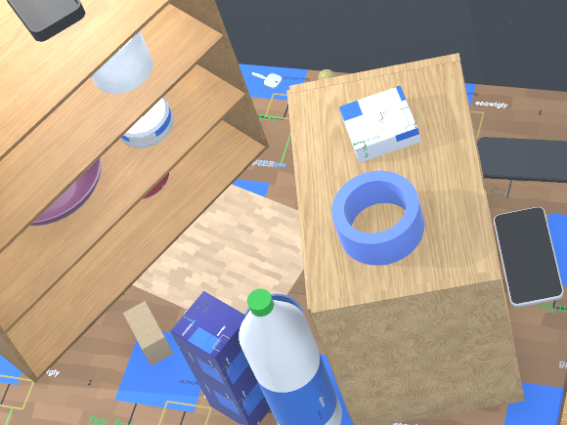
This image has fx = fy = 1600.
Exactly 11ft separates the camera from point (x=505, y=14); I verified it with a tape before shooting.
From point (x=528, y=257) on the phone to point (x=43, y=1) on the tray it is 3ft.
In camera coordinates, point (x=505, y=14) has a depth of 11ft.
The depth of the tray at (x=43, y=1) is 9ft.
